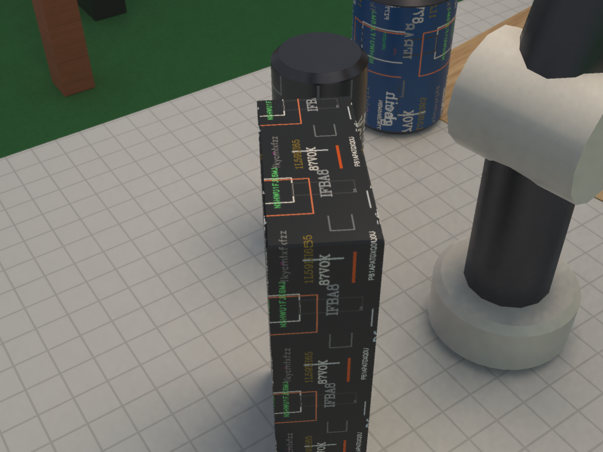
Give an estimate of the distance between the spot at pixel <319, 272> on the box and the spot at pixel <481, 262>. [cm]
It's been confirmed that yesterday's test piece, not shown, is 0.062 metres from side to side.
17.4
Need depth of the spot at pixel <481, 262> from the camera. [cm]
39.8
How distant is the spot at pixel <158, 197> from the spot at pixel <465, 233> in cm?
21.1
